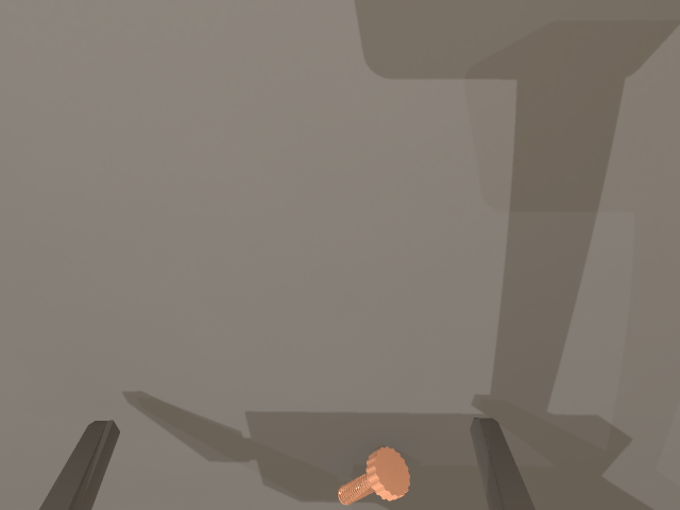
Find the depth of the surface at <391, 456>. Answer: About 0.142 m
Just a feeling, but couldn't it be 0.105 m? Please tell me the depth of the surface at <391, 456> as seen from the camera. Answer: About 0.142 m
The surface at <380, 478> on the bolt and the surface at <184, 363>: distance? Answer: About 0.066 m
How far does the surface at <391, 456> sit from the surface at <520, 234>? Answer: About 0.087 m
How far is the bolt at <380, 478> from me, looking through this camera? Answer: About 0.134 m
